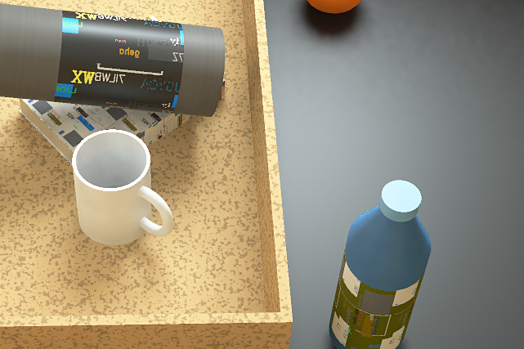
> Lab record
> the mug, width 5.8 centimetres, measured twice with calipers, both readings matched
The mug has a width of 5.8 centimetres.
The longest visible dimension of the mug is 9.1 centimetres.
